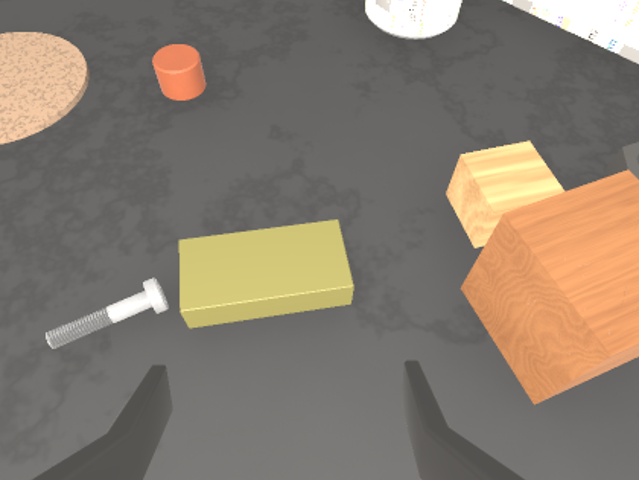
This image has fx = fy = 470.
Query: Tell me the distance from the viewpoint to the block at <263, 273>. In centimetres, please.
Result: 20 cm
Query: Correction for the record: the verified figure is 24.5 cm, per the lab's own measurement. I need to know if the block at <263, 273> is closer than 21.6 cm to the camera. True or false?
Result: false
